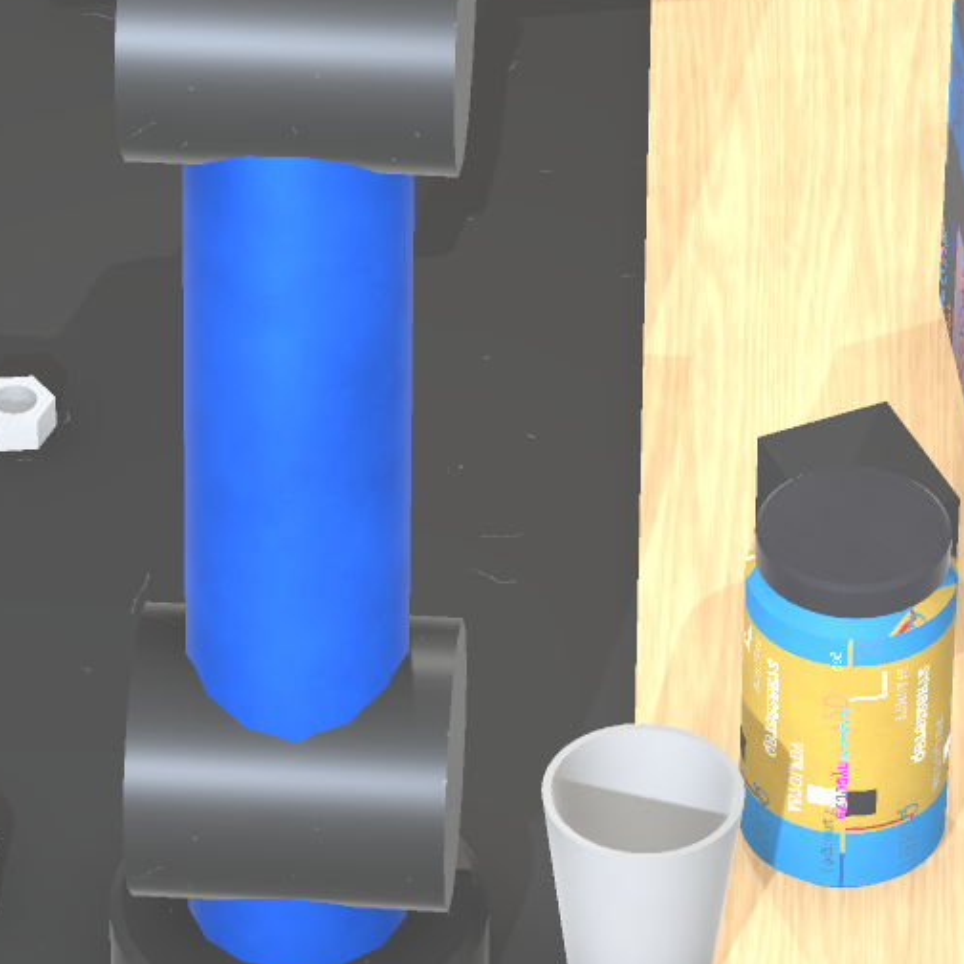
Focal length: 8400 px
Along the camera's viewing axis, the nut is 10 ft out.
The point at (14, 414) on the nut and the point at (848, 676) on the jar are 1.3 ft apart.
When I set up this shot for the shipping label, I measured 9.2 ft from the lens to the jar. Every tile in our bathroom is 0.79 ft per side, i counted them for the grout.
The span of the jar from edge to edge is 0.2 ft.
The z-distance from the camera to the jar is 9.2 ft.
